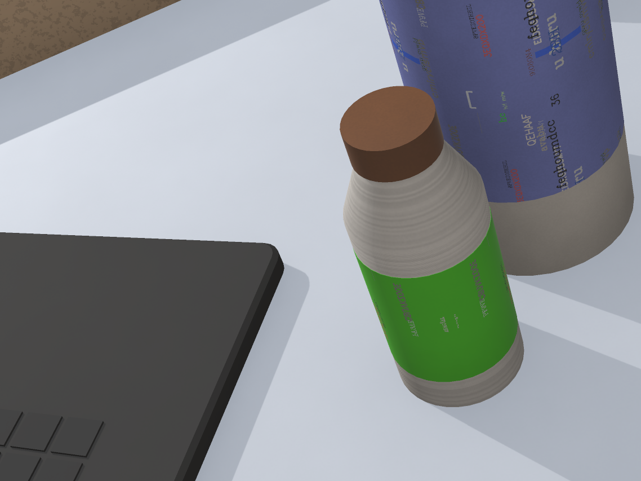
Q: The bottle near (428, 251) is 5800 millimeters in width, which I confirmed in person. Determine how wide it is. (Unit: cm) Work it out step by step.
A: 5800 millimeters can't be right, so I'll go by the picture.
Distance ≈ 39.6 cm
Opposite edges: (359, 264), (494, 228)
Span in the image = √((494 - 359)² + (264 - 228)²) = 140 px
Focal length ≈ 1210 px
Actual span = distance · span in the image / focal length = 39.6 · 140 / 1210 = 4.6 cm
